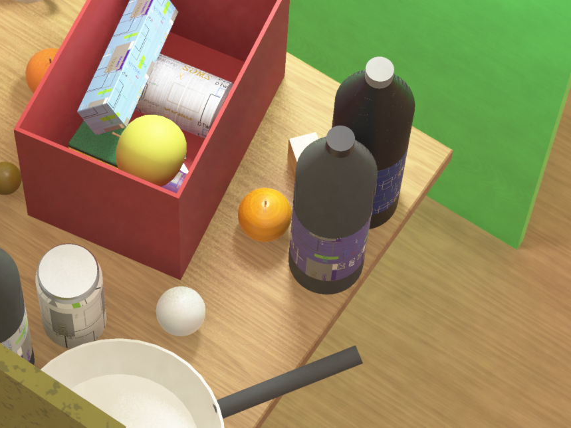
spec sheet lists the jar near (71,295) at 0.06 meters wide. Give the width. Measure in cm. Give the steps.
Actual span = 6.0 cm (as stated)
No estimate is needed, so the answer is 6.0 cm.
